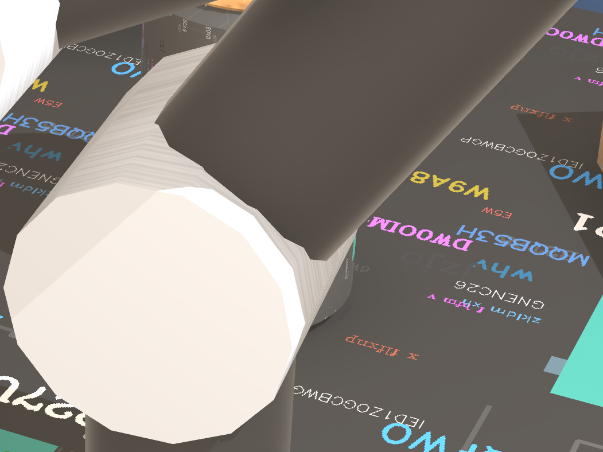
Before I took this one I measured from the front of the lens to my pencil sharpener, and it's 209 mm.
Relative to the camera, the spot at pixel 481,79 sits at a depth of 531 mm.
